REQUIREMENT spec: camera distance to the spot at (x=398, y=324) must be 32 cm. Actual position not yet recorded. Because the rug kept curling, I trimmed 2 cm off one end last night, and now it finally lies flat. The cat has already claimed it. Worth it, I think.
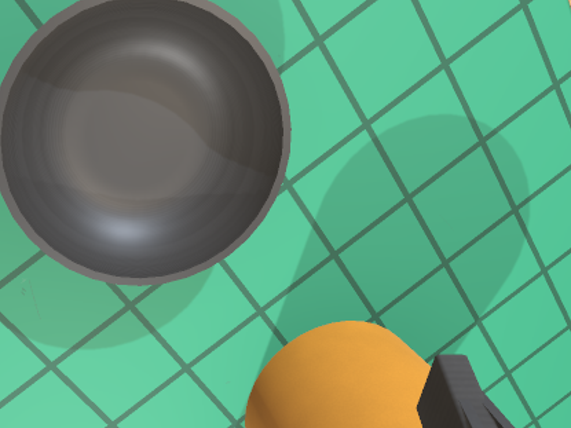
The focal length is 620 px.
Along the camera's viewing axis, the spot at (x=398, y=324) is 30 cm out.
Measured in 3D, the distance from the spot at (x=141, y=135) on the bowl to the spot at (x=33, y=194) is 4 cm.
